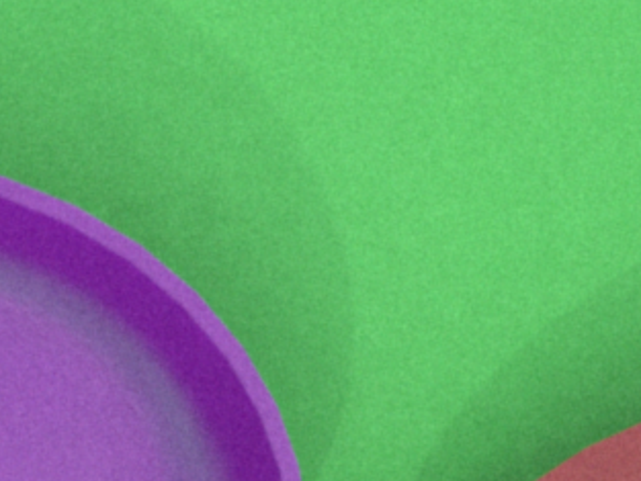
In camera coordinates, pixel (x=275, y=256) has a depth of 24 cm.
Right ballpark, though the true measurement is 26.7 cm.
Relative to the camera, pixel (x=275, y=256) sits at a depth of 26.7 cm.
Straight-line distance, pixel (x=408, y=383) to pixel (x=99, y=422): 5.8 cm.
